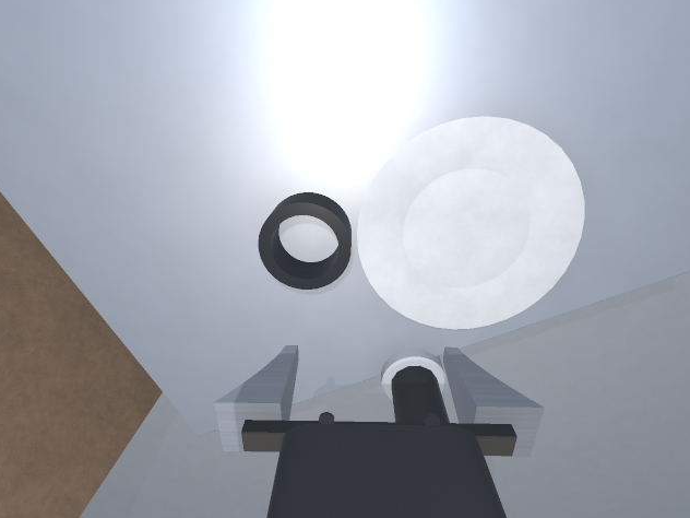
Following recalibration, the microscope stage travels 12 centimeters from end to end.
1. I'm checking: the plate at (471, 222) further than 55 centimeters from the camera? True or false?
False
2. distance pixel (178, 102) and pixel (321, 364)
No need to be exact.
38 centimeters
